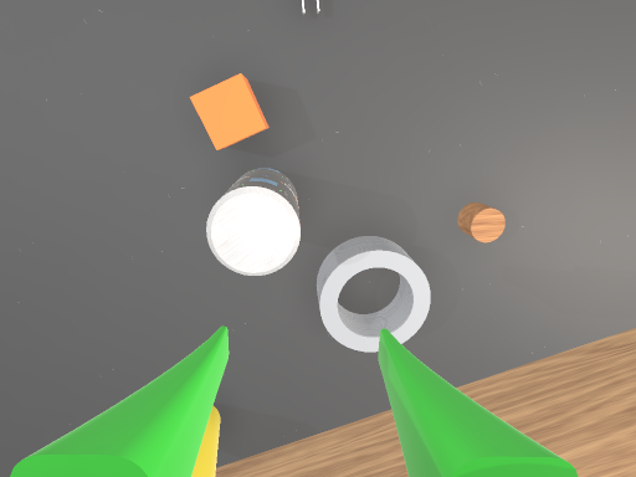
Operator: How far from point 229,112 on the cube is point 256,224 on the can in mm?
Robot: roughly 110 mm
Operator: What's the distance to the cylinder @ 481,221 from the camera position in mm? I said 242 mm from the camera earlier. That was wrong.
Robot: Estimated at 364 mm.
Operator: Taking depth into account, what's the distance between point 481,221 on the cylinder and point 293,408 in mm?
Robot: About 306 mm apart.
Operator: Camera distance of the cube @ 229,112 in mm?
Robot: Looks like 304 mm.
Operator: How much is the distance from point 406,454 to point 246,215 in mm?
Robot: approx 179 mm
